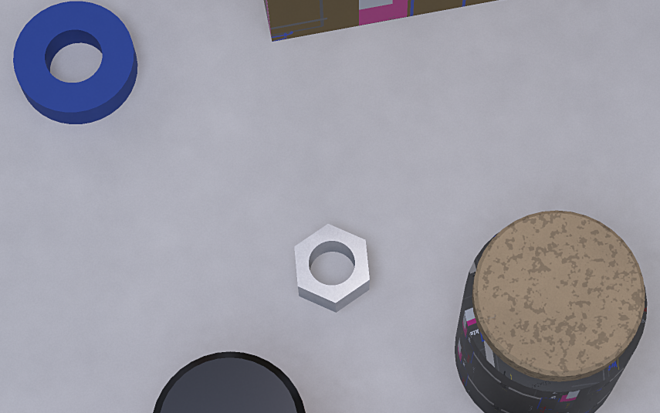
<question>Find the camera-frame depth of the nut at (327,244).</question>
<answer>It's about 40.2 inches away.</answer>
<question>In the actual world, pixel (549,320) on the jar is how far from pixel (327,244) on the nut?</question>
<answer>About 6.7 inches.</answer>
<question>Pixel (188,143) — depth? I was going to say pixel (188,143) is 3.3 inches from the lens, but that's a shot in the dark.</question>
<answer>I'd estimate 41.5 inches.</answer>
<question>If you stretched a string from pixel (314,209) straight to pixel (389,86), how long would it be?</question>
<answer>About 3.3 inches, straight-line.</answer>
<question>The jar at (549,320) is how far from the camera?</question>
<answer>It's about 35.1 inches away.</answer>
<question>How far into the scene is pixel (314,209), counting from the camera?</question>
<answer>About 41 inches.</answer>
